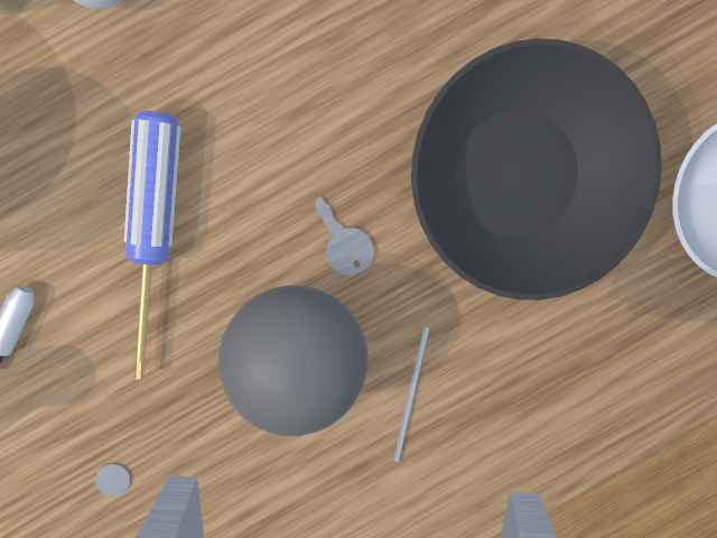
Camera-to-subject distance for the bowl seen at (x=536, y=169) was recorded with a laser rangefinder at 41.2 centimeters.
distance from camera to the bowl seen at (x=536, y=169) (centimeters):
41.2
